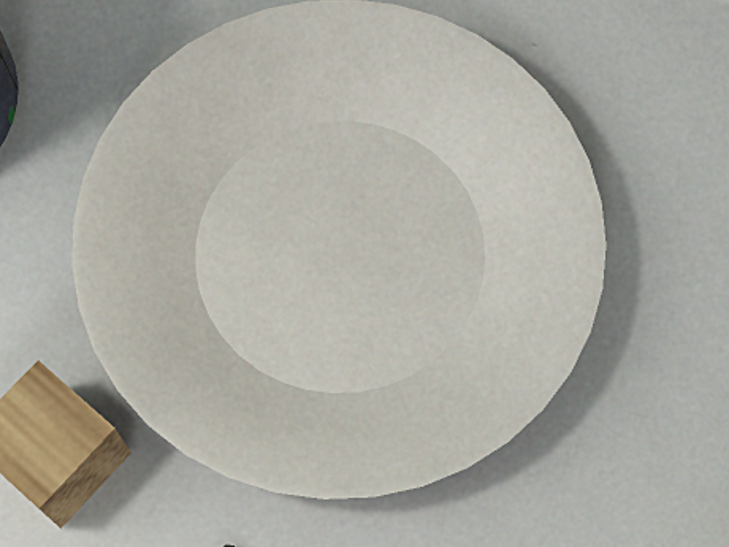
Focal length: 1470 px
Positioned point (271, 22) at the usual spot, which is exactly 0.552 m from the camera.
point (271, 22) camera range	0.552 m
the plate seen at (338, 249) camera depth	0.542 m
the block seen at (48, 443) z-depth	0.484 m
